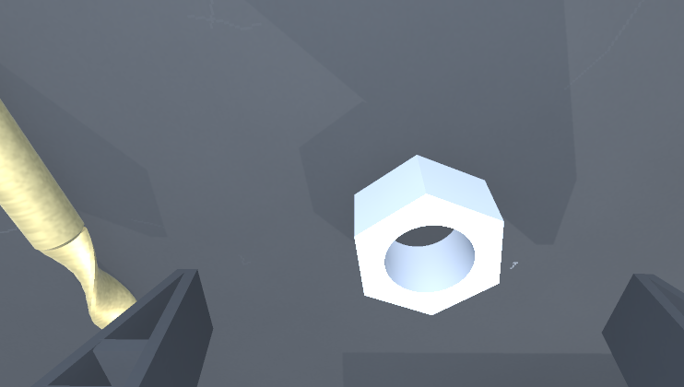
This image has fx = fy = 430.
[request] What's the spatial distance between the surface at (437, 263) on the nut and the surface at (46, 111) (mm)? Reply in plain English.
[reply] Close to 79 mm.
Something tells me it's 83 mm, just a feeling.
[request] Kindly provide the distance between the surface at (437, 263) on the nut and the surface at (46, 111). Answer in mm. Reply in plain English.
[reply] roughly 79 mm
